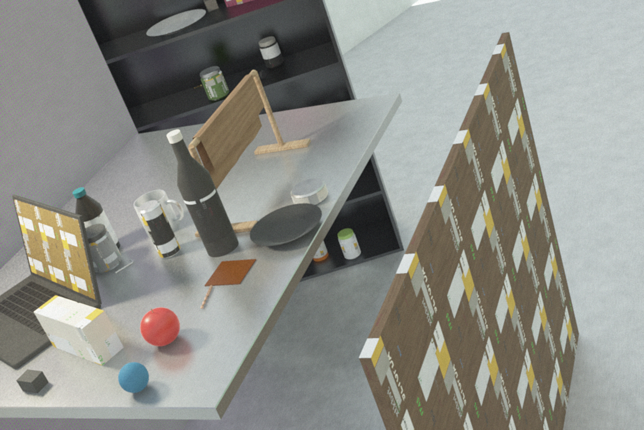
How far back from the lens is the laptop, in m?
The camera is 2.21 metres from the laptop.
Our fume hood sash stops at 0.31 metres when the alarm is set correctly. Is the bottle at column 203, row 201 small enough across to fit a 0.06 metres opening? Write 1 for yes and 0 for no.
0
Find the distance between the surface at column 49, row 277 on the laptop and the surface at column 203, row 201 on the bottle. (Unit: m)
That's roughly 0.48 metres.
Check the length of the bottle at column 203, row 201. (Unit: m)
That's around 0.31 metres.
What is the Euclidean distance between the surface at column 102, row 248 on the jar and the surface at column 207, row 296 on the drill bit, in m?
My estimate is 0.37 metres.
